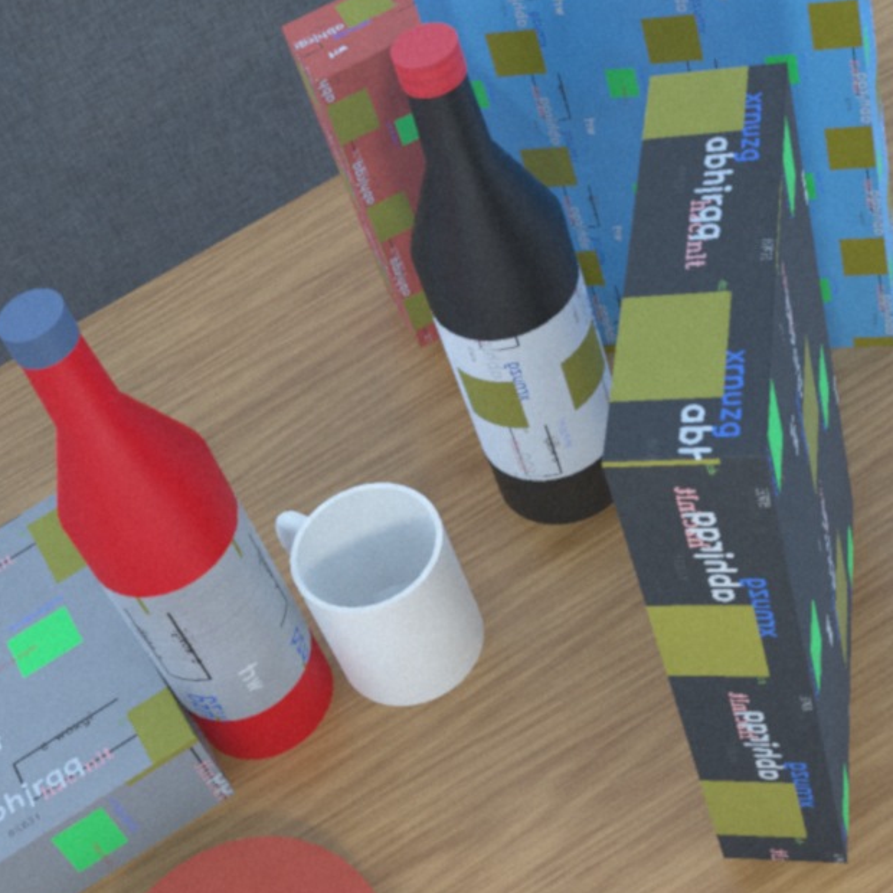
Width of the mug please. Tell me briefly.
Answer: Maybe 7.5 cm.
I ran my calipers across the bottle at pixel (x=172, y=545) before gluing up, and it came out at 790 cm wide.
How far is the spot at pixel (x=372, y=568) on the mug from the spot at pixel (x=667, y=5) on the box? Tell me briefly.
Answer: Looks like 32.8 cm.
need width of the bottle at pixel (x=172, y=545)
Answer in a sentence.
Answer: That 790 cm doesn't fit this picture. I'd estimate 7.3 cm.
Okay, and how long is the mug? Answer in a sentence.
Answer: That's around 11.3 cm.
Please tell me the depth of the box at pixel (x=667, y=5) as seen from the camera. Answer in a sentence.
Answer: The camera is 83.7 cm from the box at pixel (x=667, y=5).
